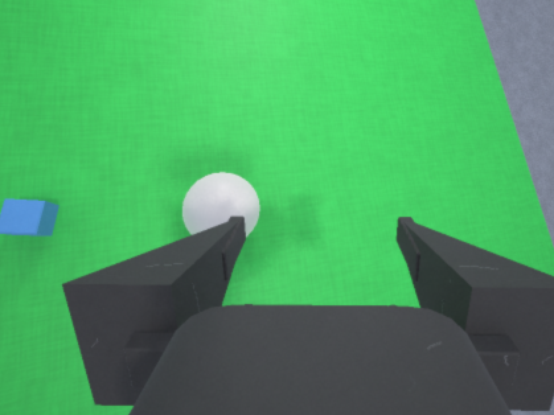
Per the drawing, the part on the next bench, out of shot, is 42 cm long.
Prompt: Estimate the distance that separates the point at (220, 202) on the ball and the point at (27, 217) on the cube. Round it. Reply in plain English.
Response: Taking depth into account, the point at (220, 202) on the ball and the point at (27, 217) on the cube are 15 cm apart.

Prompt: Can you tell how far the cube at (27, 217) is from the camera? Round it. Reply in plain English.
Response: The camera is separated from the cube at (27, 217) by 28 cm.

